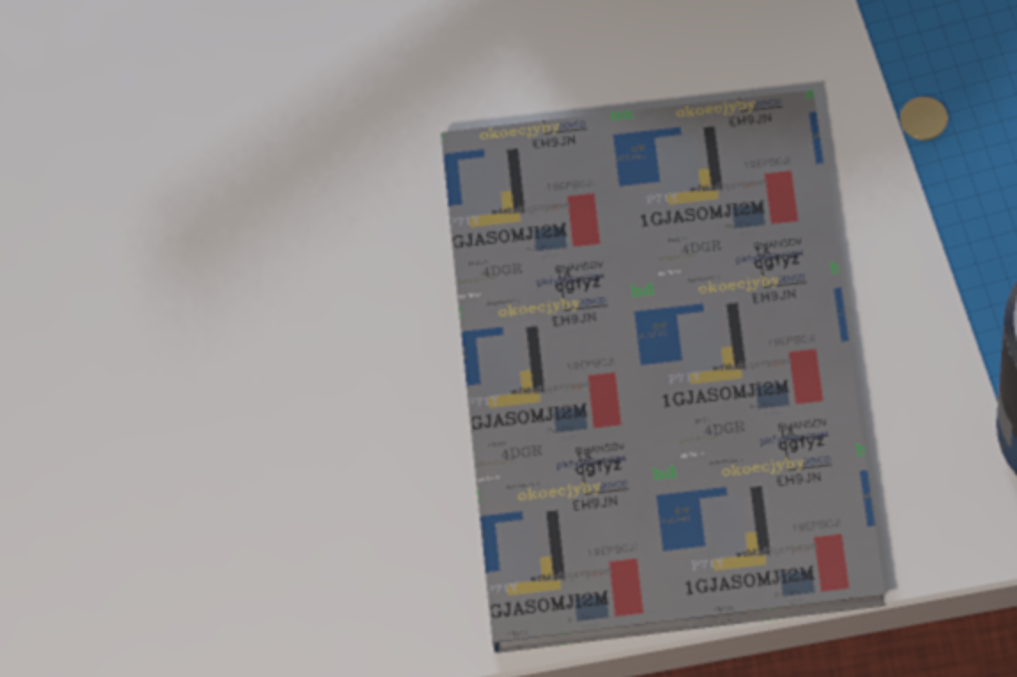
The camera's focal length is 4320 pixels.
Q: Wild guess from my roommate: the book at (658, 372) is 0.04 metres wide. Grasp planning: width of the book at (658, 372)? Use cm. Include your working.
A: Depth ~ 183.5 cm
Endpoints: (468, 392), (849, 347)
Size in pixels = sqrt((849 - 468)**2 + (392 - 347)**2) = 384 px
Physical size = depth * size in pixels / focal length = 183.5 * 384 / 4320 = 16.3 cm
